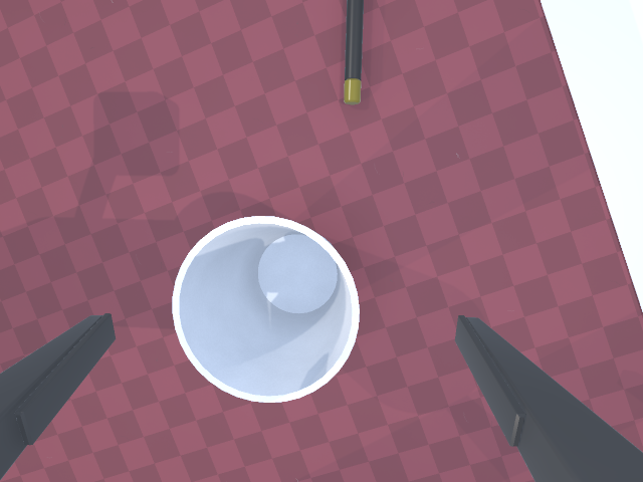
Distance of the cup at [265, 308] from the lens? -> Around 25.8 centimetres.
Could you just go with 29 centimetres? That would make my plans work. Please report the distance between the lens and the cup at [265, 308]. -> Around 25.8 centimetres.
